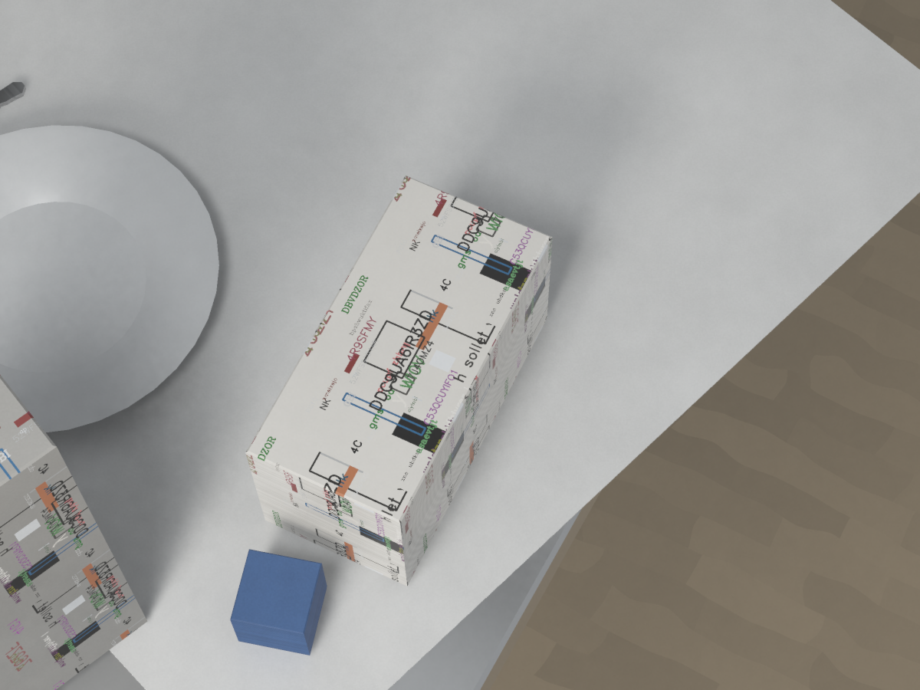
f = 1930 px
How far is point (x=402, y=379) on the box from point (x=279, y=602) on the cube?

96 millimetres

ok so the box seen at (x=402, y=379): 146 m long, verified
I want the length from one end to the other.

It looks closer to 146 millimetres, so I'd double-check that 146 m.

